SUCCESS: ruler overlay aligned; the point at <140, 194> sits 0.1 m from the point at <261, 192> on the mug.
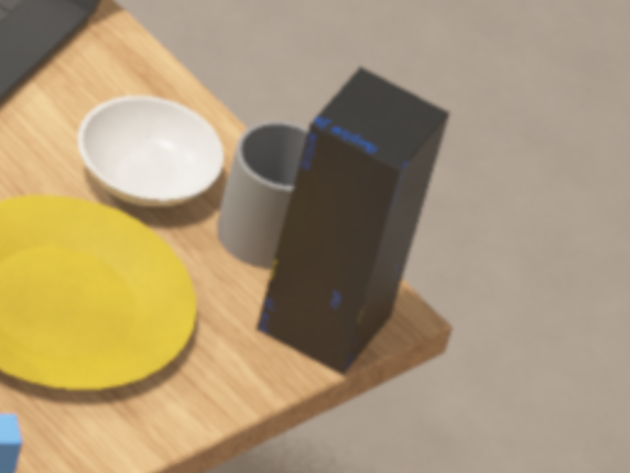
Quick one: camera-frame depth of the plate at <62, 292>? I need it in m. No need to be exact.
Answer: 4
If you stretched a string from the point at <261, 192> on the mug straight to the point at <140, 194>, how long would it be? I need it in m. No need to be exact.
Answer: 0.1
